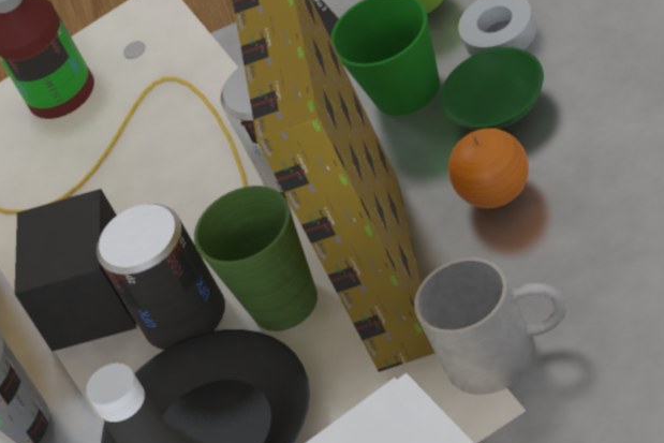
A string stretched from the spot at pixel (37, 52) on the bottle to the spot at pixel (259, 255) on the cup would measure 1.3 ft.
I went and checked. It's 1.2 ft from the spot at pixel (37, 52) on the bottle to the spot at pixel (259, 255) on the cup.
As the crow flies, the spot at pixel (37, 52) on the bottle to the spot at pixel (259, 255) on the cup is 1.2 ft.
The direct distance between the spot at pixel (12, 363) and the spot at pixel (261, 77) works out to 1.1 ft.
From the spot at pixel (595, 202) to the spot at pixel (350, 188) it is 0.8 ft.
